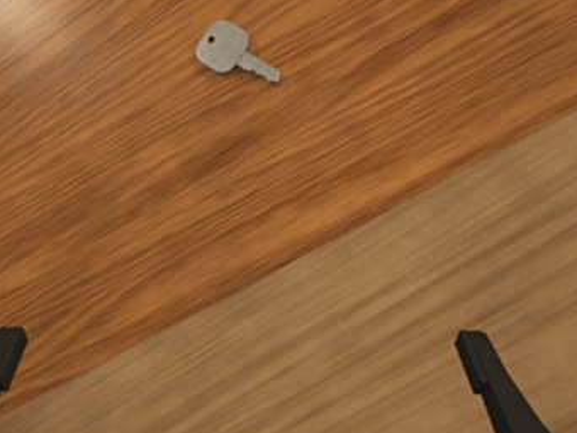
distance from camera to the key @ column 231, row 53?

Around 27.4 cm

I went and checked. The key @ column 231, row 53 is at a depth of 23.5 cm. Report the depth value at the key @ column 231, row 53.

23.5 cm

